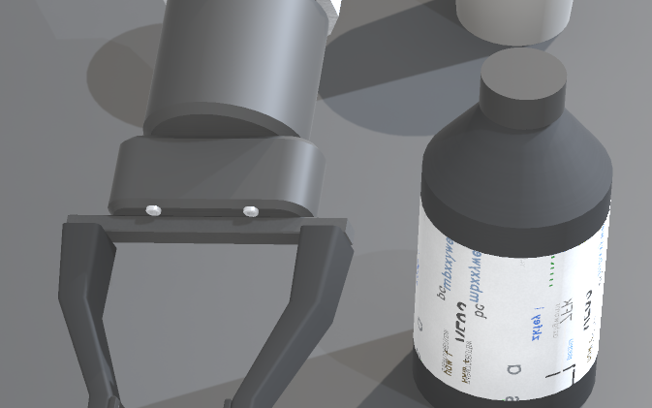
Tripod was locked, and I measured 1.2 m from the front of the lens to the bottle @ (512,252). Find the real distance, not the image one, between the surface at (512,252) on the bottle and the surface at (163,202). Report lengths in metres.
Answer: 0.12
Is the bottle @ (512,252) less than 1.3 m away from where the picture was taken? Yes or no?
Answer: yes
